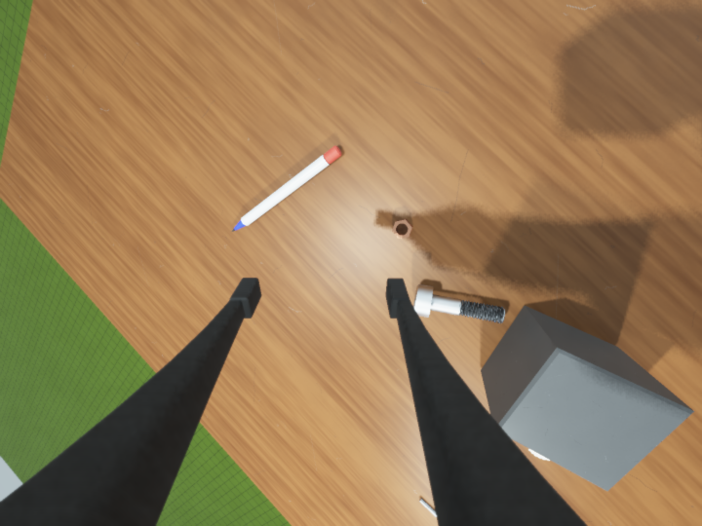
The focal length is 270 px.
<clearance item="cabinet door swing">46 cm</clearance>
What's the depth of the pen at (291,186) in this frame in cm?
21.4 cm
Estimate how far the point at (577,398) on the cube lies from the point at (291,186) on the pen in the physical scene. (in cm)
22 cm
